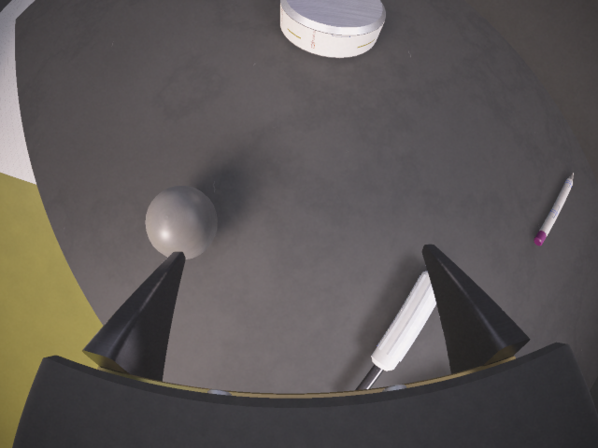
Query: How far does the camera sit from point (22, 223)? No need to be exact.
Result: That's 43 cm.
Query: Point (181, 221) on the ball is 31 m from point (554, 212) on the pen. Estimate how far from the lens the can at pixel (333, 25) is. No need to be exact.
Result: It's 15 cm away.
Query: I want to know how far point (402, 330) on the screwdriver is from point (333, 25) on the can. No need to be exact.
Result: Straight line: 21 cm.
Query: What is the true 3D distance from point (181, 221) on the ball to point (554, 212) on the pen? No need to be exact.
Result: About 31 cm, going by the photo. Is 31 m a typo?
